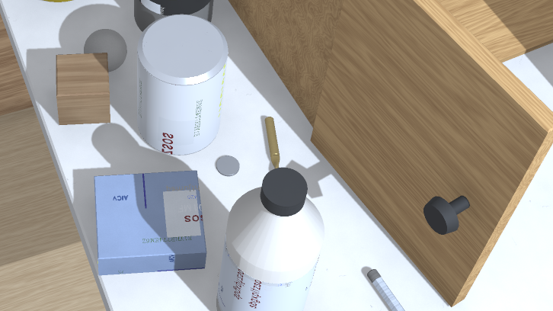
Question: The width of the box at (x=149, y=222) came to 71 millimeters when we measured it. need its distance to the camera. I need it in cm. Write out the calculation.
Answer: Actual size ≈ 7.1 cm (from the question)
Endpoints: (96, 225), (202, 219)
Apparent size = √((202 − 96)² + (225 − 219)²) = 106 px
Focal length ≈ 1040 px
Depth = focal length × actual size ÷ apparent size = 1040 × 7.1 ÷ 106 = 69.7 cm
